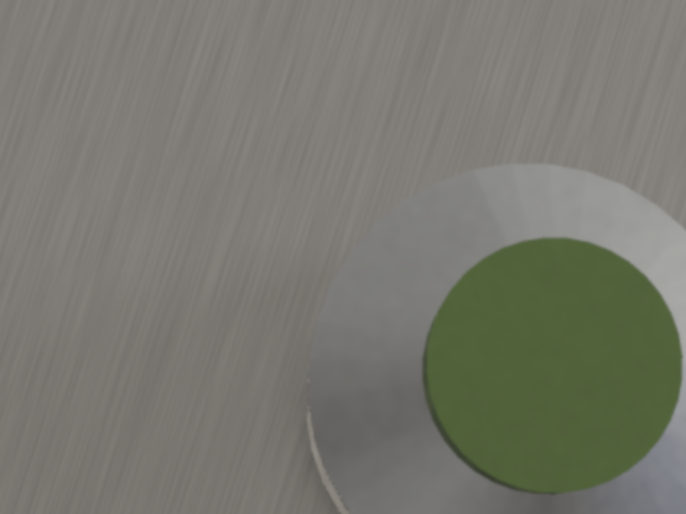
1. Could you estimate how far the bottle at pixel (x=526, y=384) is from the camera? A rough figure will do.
Approx. 0.33 meters
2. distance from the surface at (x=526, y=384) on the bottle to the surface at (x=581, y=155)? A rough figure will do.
Approx. 0.14 meters
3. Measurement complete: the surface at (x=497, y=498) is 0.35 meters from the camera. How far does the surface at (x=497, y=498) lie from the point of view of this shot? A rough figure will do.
0.35 meters
